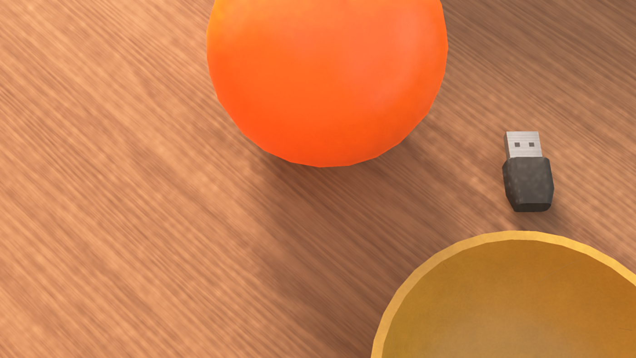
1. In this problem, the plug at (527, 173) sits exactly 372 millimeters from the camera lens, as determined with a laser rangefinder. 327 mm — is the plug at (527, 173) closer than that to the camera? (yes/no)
No
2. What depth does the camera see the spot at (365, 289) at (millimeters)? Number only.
359
